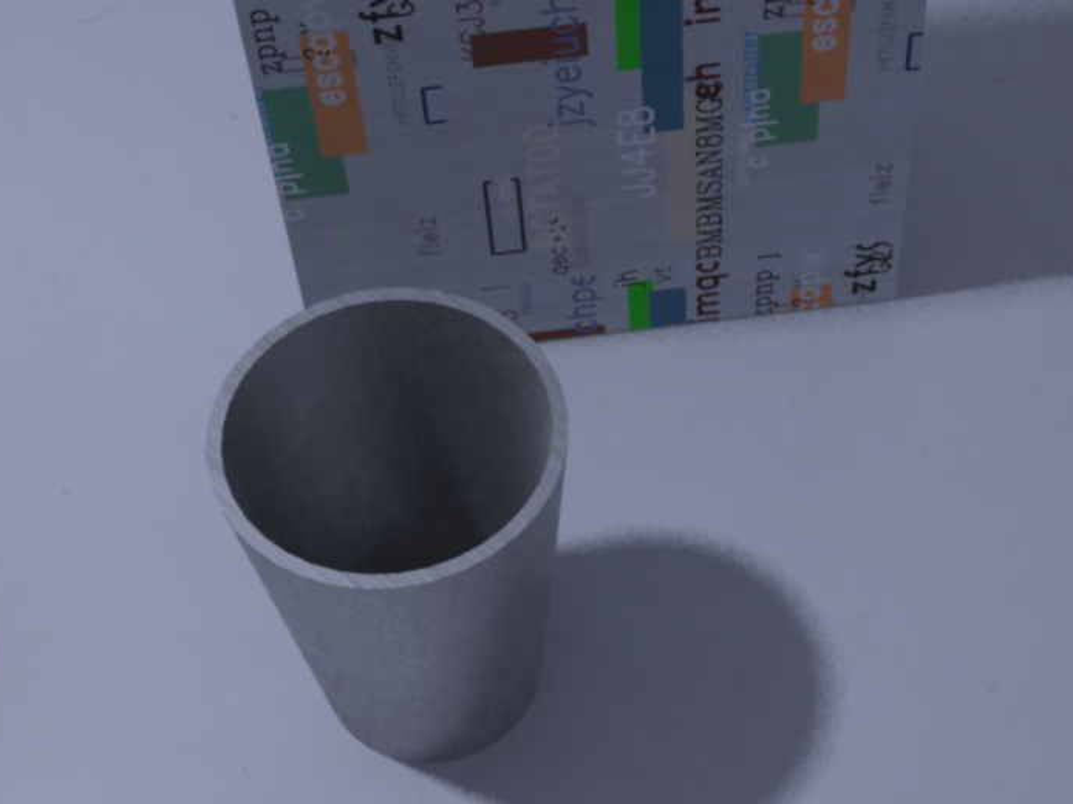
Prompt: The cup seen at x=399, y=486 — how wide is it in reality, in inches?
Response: 2.6 in

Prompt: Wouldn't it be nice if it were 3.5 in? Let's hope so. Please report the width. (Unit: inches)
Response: 2.6 in

